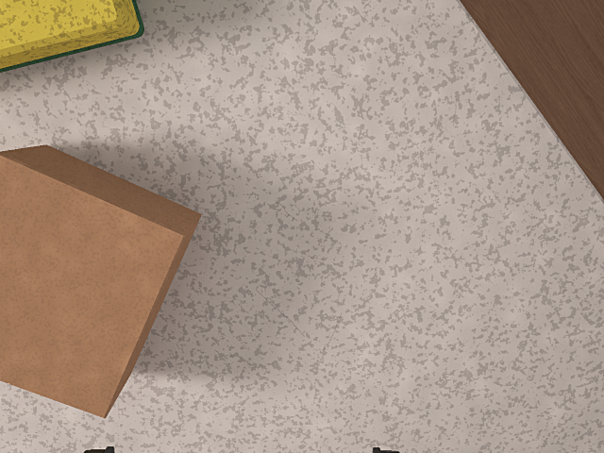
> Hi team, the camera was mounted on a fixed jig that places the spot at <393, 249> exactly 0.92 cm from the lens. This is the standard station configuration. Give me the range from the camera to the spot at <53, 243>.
Roughly 16.9 cm
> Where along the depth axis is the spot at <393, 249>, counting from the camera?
That 0.92 cm doesn't fit this picture. I'd estimate 21.3 cm.
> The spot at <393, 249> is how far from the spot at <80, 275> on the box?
Roughly 13.8 cm
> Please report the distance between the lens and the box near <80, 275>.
Roughly 17.3 cm
